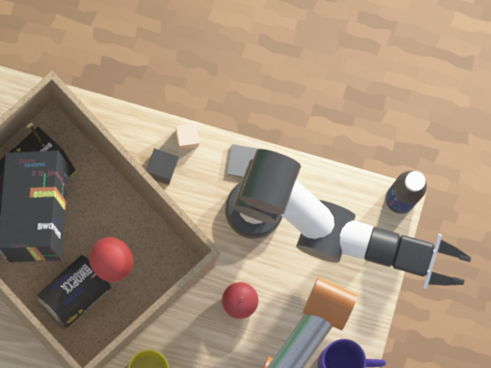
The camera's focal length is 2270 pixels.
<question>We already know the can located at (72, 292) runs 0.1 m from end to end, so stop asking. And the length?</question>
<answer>0.1 m.</answer>
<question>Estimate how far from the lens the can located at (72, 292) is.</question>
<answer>3.6 m.</answer>
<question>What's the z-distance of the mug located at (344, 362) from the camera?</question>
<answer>3.66 m.</answer>
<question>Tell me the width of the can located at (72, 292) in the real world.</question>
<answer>0.07 m.</answer>
